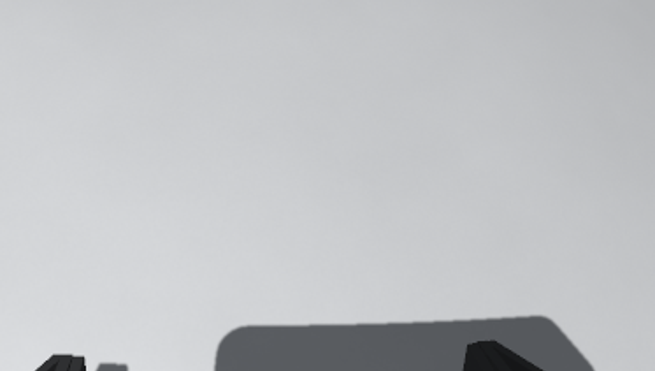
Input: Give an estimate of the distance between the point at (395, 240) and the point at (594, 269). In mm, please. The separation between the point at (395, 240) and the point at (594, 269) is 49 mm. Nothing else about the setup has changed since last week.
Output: 49 mm
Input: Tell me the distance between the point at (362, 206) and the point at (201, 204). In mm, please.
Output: 35 mm
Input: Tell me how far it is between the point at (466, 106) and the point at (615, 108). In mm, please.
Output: 47 mm
